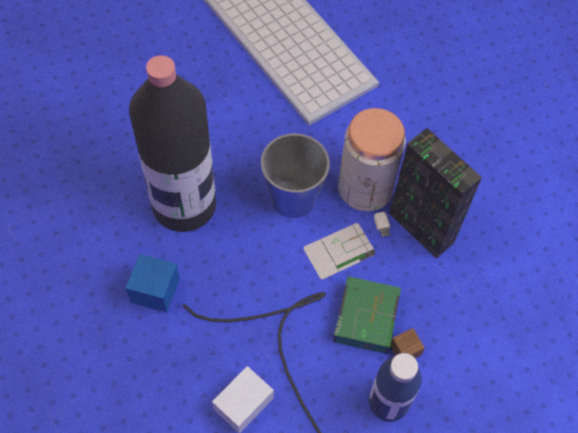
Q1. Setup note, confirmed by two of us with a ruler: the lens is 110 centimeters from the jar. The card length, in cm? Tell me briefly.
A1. 8.3 centimeters end to end.

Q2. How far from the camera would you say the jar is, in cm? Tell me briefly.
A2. 110 centimeters from the camera.

